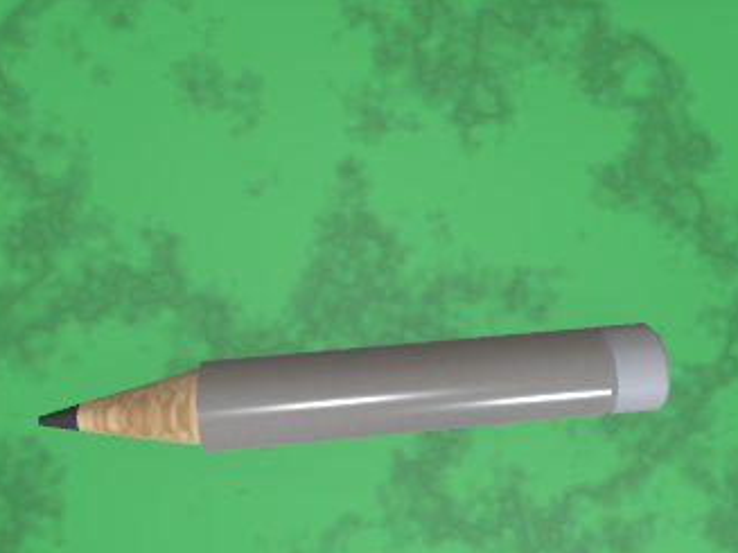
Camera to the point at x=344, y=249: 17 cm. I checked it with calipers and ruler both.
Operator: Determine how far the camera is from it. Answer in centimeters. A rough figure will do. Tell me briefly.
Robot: Based on your figure, 17 cm.
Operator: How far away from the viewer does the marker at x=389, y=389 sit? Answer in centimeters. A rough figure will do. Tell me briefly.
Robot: The camera is 16 cm from the marker at x=389, y=389.
